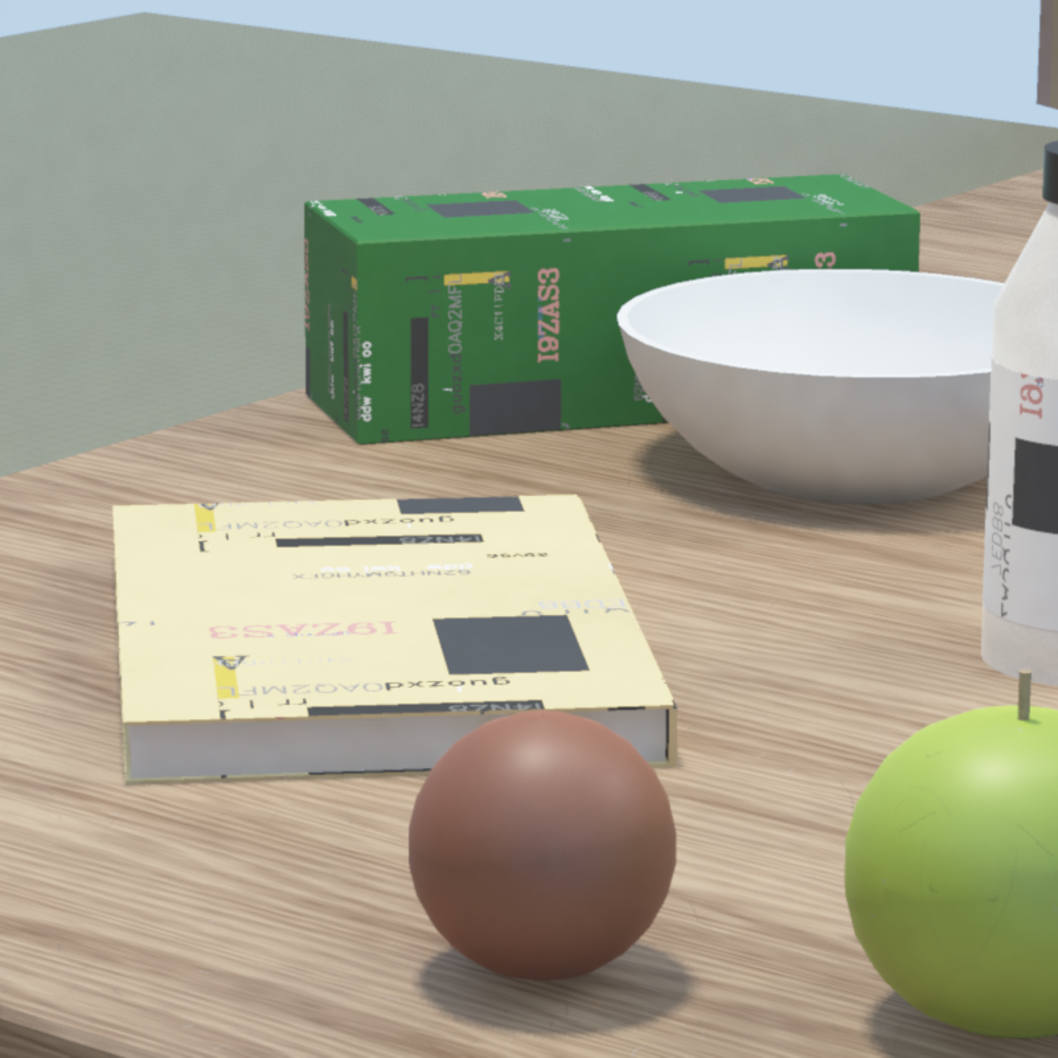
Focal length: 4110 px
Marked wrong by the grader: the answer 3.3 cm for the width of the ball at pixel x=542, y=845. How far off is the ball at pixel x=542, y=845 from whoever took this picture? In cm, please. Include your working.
Physical size ≈ 5.6 cm
Edge pixels: (447, 940), (637, 750)
Apparent size = √((637 - 447)² + (940 - 750)²) = 269 px
Depth = focal length × physical size / apparent size = 4110 × 5.6 / 269 = 85.6 cm
